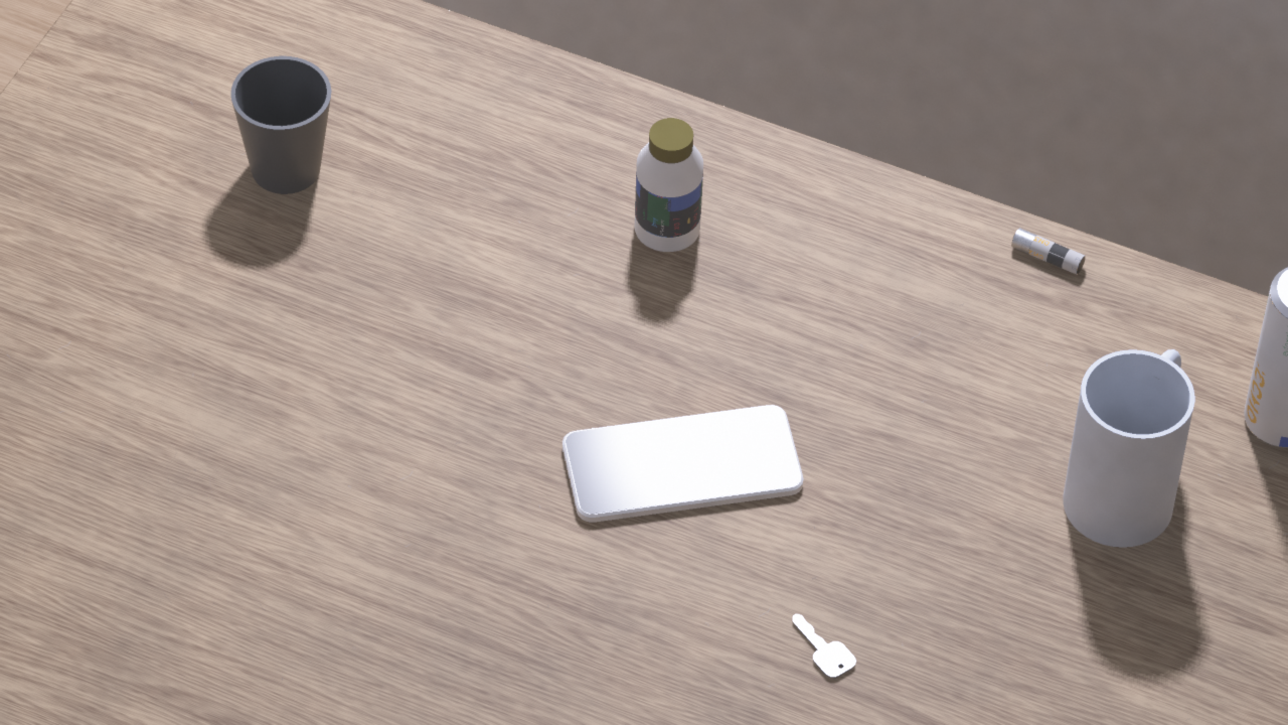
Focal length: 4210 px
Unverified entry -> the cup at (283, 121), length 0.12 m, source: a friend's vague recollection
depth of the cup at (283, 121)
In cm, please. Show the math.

Real size ≈ 9.5 cm
Opposite edges: (280, 56), (280, 193)
Size in pixels = 193 - 56 = 137 px
Distance from the camera = focal length × real size / size in pixels = 4210 × 9.5 / 137 = 291.9 cm
